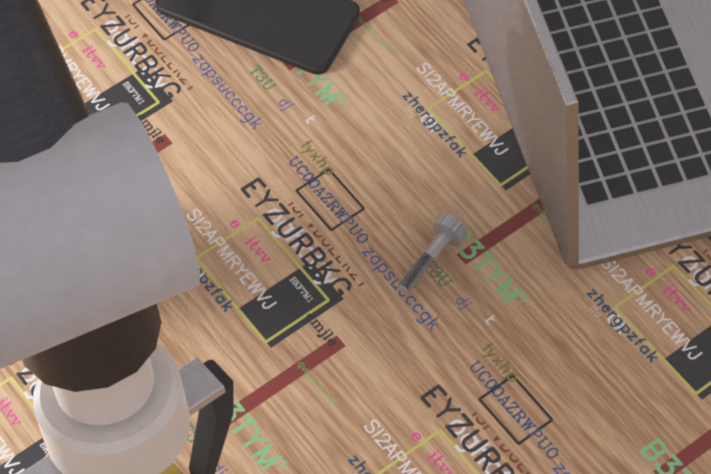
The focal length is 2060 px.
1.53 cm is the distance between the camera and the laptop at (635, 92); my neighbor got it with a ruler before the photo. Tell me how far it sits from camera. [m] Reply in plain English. Roughly 1.53 m. The 1.53 cm figure must have the wrong number or unit.
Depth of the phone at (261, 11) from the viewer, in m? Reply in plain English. Roughly 1.57 m.
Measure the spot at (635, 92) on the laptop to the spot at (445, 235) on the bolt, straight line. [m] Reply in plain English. Roughly 0.19 m.
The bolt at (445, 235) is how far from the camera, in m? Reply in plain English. 1.46 m from the camera.
